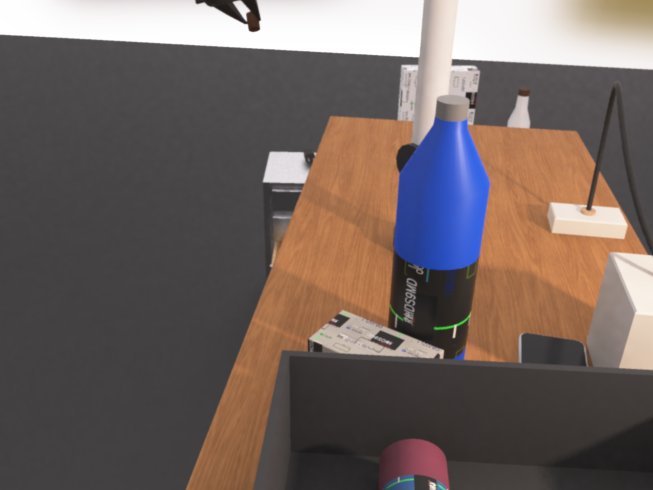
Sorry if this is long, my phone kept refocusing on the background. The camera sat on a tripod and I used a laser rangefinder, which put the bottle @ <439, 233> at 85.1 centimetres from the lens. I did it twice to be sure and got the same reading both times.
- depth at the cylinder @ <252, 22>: 159 centimetres
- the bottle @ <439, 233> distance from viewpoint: 85.1 centimetres
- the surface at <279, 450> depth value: 74.1 centimetres
